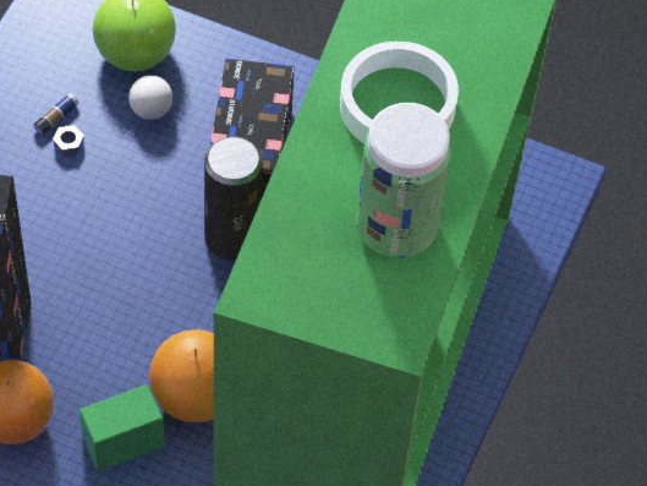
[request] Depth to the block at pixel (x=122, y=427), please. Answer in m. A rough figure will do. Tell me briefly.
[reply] 1.9 meters from the camera.
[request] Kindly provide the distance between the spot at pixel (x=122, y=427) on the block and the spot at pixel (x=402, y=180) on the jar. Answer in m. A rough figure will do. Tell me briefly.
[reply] That's roughly 0.4 meters.
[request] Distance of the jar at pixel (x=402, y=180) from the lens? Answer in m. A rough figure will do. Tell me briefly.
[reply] 1.5 meters from the camera.
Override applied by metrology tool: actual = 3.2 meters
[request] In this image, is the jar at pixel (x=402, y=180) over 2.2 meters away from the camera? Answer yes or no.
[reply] yes
